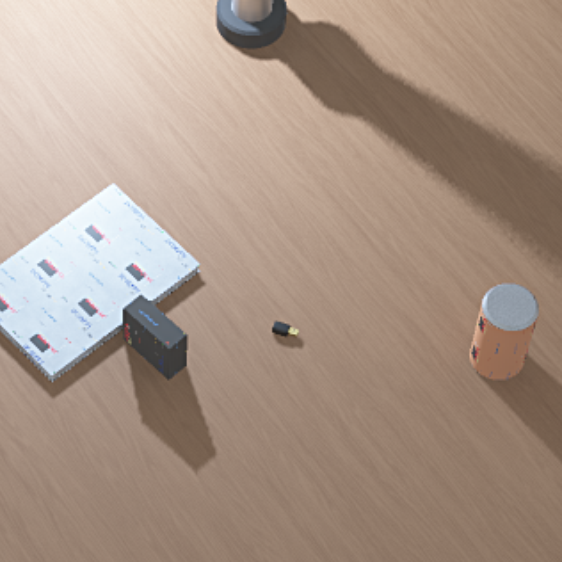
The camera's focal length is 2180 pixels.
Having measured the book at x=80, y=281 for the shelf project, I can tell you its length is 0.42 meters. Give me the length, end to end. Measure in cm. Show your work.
Real span = 42.0 cm (from the question)
There's nothing to calculate: the length is 42.0 cm.
